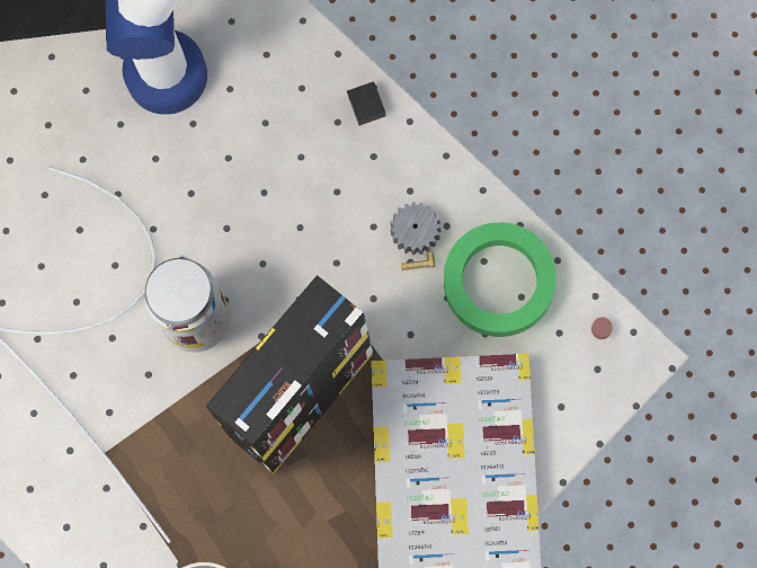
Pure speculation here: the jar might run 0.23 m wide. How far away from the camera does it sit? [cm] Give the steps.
Real span ≈ 6.6 cm
Opposite edges: (158, 324), (217, 285)
Span in the image = √((217 − 158)² + (324 − 285)²) = 71 px
Focal length ≈ 2000 px
Distance from the camera = focal length × real span ÷ span in the image = 2000 × 6.6 ÷ 71 = 185.9 cm
